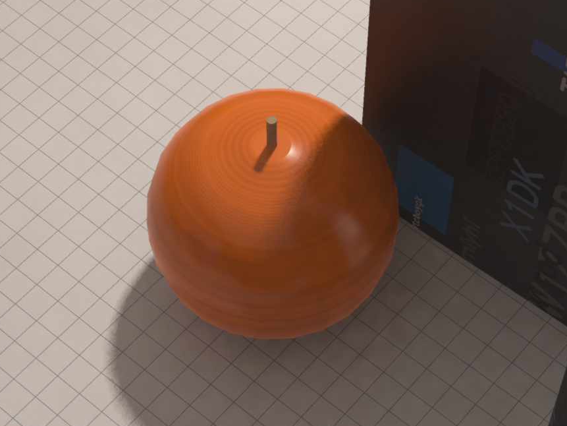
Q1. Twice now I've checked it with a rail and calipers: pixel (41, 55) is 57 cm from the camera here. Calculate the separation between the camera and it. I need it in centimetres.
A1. 57 cm.

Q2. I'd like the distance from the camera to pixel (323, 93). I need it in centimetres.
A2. About 56 cm.

